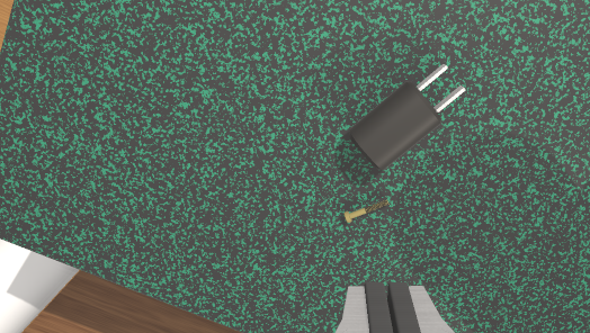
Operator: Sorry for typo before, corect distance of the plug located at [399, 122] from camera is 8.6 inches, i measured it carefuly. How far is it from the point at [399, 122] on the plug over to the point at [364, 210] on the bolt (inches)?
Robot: About 2 inches
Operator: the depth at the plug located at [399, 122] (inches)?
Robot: 8.6 inches
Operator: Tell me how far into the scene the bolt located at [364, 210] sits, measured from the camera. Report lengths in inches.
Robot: About 9.8 inches
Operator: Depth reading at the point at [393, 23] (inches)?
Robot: About 8.9 inches
